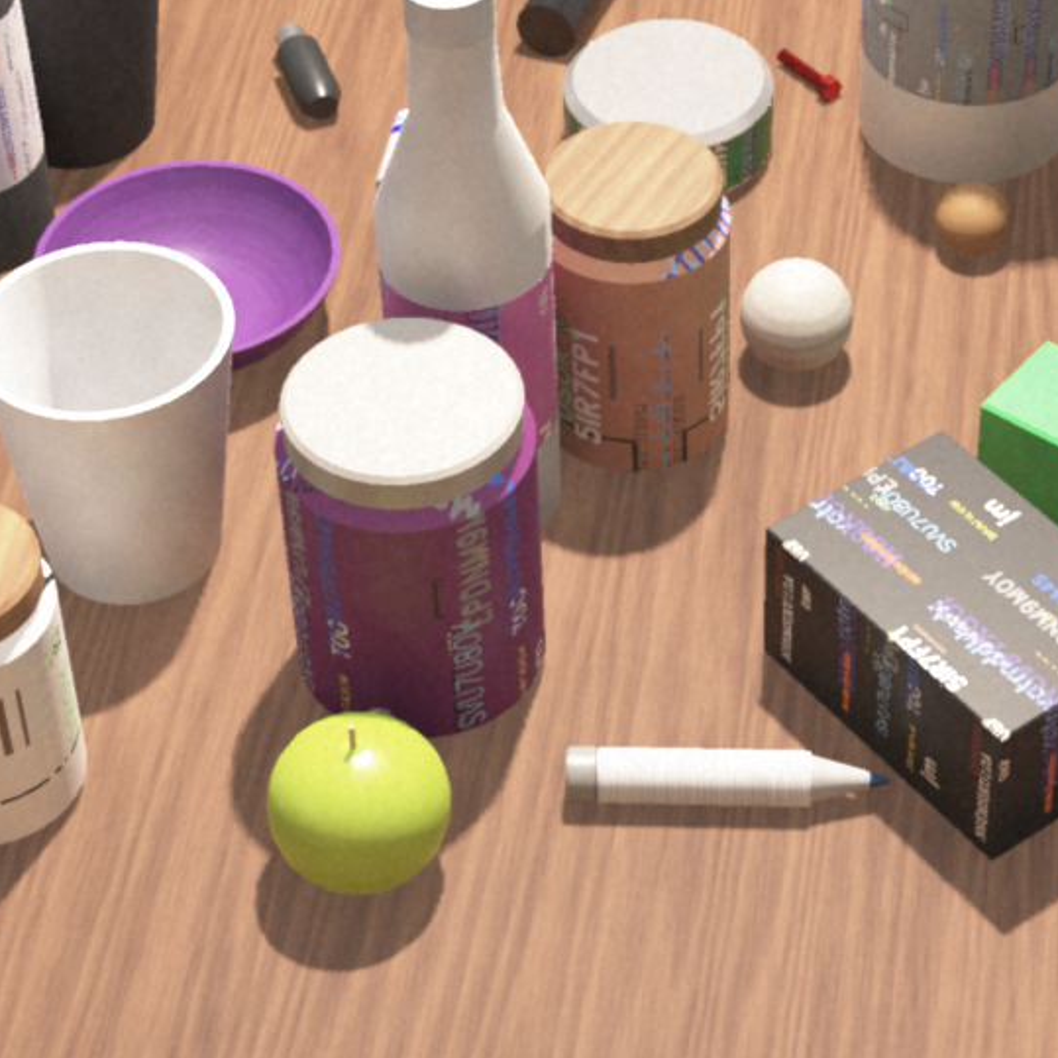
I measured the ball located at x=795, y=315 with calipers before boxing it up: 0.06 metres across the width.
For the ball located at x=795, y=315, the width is 0.06 metres.
